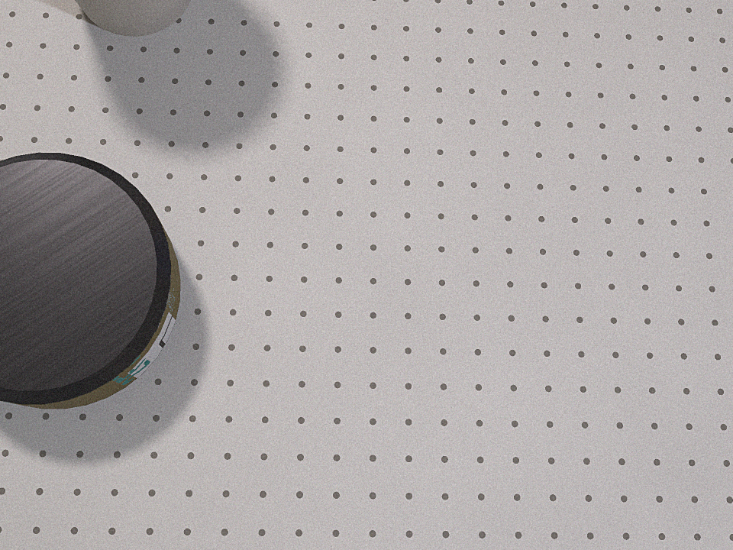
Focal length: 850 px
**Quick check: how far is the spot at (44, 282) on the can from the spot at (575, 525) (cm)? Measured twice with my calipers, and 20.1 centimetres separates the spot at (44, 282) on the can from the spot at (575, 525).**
20.1

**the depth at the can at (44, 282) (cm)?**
27.1

